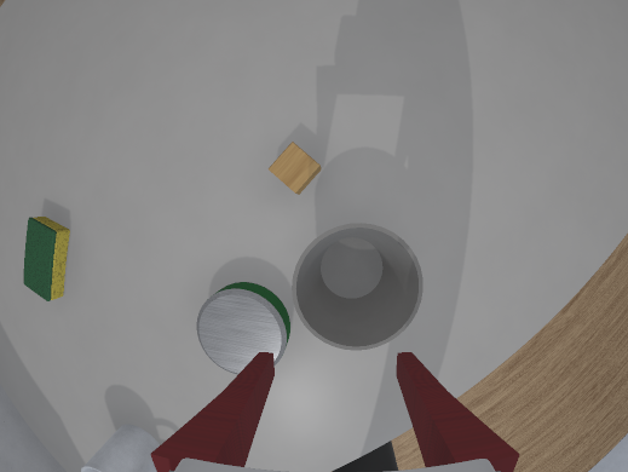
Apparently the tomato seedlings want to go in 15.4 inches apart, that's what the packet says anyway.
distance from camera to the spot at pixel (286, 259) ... 11.6 inches.
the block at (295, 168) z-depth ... 10.1 inches.
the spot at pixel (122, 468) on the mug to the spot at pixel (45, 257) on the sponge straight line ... 10.2 inches.
